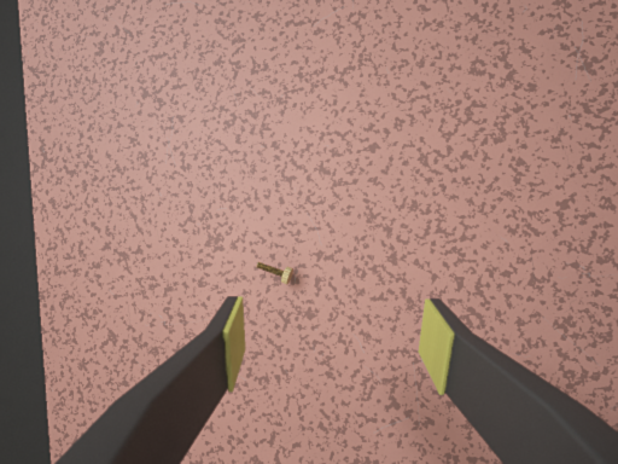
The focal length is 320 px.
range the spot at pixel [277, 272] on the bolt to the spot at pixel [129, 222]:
130 mm
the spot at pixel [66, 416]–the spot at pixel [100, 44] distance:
306 mm
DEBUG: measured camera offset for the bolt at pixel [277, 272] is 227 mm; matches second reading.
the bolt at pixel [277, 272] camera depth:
227 mm
